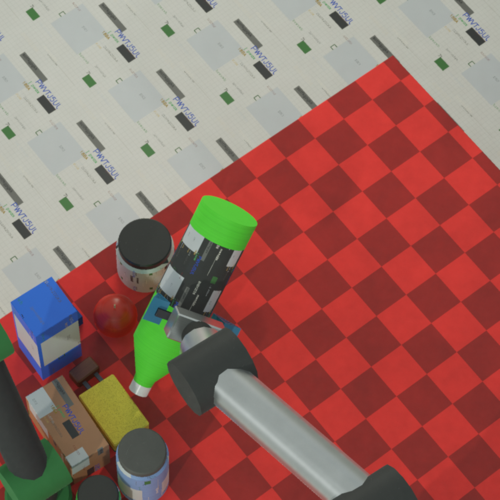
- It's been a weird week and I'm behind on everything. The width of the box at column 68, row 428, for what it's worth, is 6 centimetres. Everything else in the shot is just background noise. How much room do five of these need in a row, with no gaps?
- 30 centimetres
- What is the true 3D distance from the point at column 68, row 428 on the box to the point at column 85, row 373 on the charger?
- 11 centimetres
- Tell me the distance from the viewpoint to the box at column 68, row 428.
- 230 centimetres
